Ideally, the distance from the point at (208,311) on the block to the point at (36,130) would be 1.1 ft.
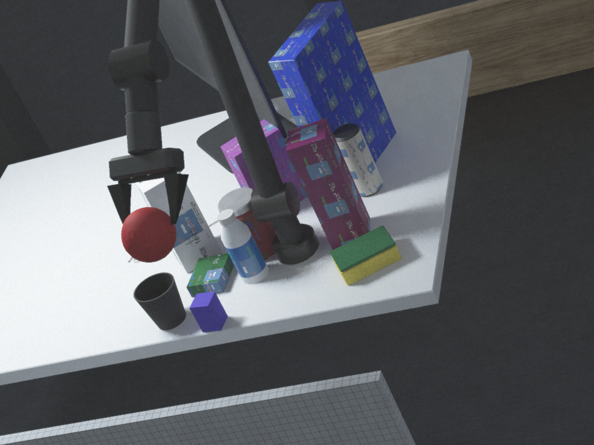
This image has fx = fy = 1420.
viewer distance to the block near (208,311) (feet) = 7.9
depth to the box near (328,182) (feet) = 8
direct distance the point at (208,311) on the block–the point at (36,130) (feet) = 5.5
